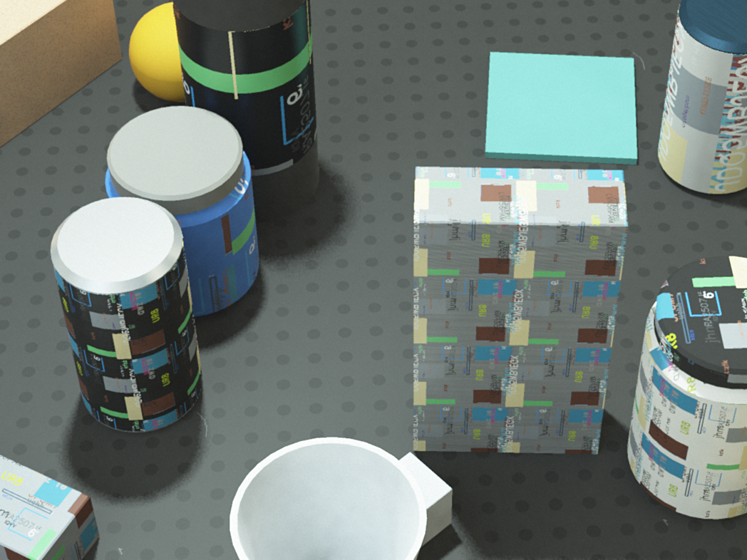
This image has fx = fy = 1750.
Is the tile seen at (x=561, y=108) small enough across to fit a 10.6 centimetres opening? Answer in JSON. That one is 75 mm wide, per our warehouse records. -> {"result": true}
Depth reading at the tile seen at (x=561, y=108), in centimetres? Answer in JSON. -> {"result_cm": 89}
